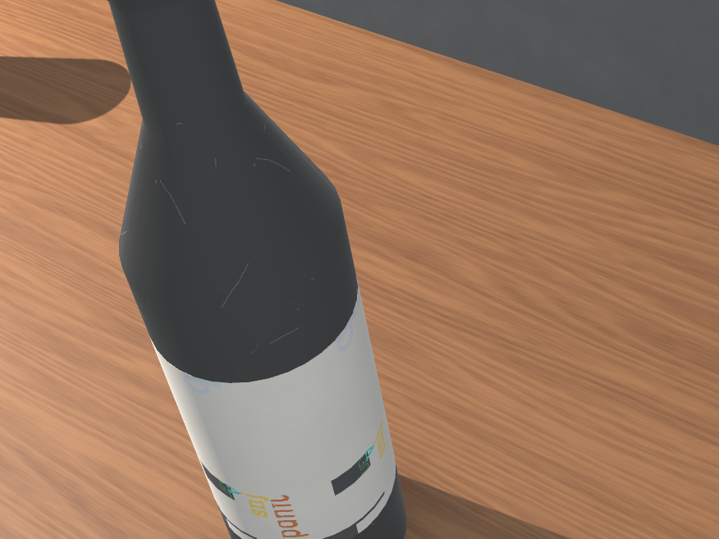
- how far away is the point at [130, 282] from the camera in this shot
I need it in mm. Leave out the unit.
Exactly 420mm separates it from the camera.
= 420
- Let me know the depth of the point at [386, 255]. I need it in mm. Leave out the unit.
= 672
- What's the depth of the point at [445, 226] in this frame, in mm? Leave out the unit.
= 681
